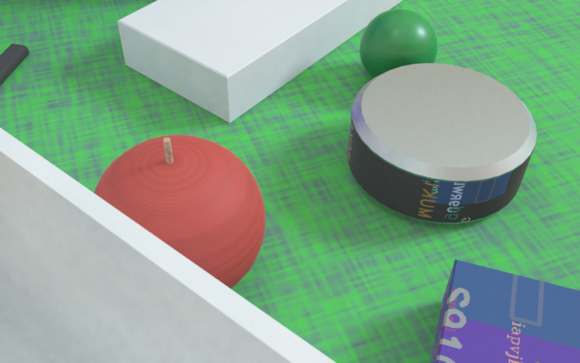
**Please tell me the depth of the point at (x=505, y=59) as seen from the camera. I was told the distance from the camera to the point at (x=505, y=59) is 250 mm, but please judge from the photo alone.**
396 mm, roughly.

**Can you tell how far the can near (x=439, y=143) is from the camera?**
Its depth is about 286 mm.

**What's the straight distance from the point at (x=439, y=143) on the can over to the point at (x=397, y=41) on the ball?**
I'd say 81 mm.

